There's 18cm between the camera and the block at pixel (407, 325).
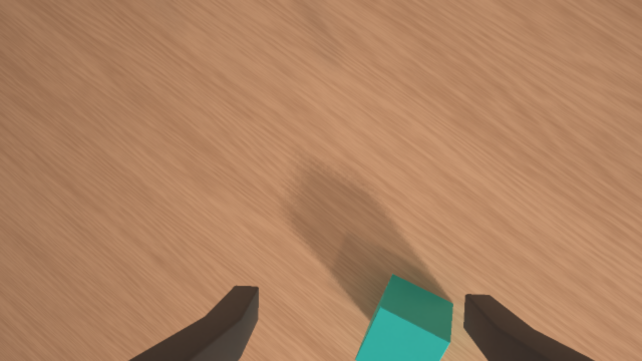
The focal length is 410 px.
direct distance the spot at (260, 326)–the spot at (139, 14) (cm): 19.4
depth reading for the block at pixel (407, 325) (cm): 18
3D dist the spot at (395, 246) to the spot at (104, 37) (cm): 20.4
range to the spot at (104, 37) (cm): 23.8
